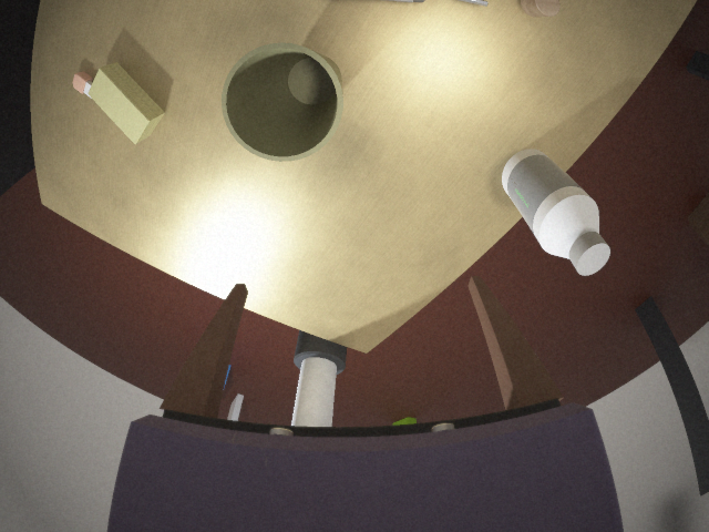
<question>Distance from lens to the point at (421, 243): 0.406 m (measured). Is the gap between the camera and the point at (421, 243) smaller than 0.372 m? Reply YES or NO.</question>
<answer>NO</answer>
